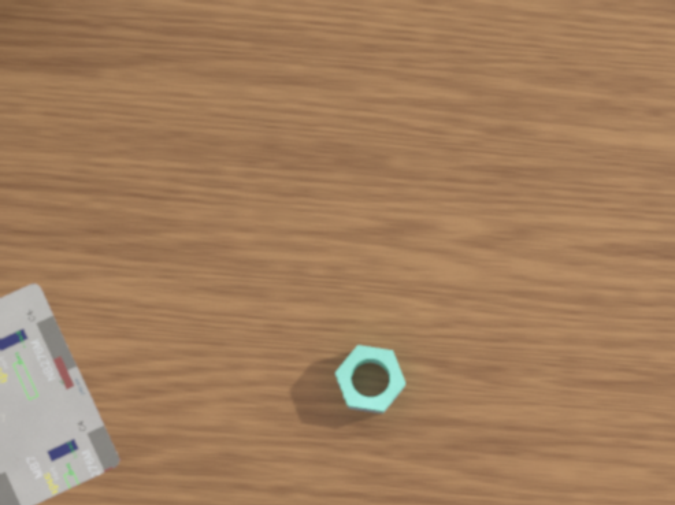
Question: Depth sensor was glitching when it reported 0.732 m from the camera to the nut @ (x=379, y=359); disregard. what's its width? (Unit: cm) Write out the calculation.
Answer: Depth ≈ 74.9 cm
Edge pixels: (335, 374), (404, 384)
Span in pixels = √((404 - 335)² + (384 - 374)²) = 70 px
Focal length ≈ 1790 px
Actual span = depth × span in pixels / focal length = 74.9 × 70 / 1790 = 2.9 cm
